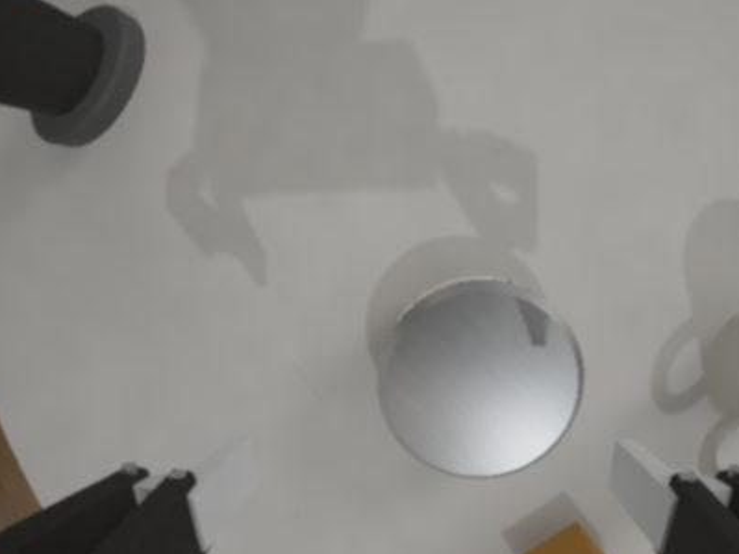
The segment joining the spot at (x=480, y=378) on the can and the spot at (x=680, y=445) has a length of 13.5 centimetres.
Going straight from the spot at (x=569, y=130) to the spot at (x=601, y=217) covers 4.4 centimetres.
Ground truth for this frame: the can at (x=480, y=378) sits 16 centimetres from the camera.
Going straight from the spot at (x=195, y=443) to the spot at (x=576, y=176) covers 24.9 centimetres.
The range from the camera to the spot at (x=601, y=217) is 18.1 centimetres.
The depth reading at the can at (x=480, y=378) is 16 centimetres.
